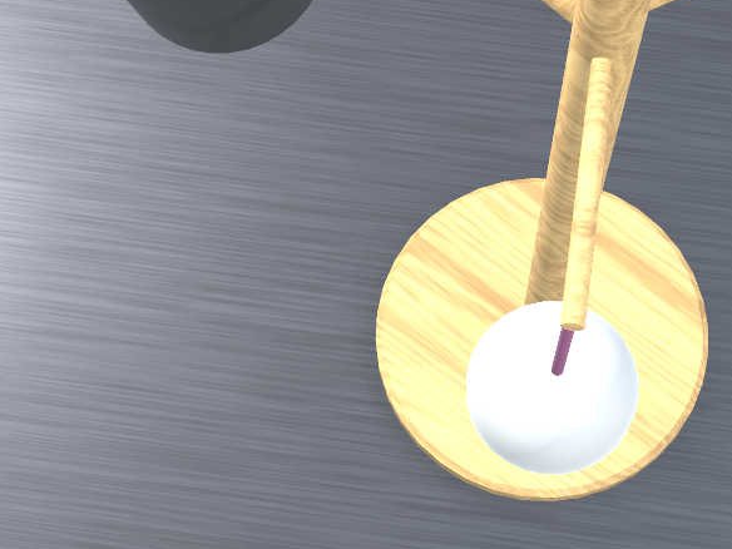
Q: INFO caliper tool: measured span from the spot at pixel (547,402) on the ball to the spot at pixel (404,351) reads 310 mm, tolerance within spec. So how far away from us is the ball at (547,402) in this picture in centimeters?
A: about 71.4 centimeters
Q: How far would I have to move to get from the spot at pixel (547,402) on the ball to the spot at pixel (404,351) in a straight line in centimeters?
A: 31 centimeters
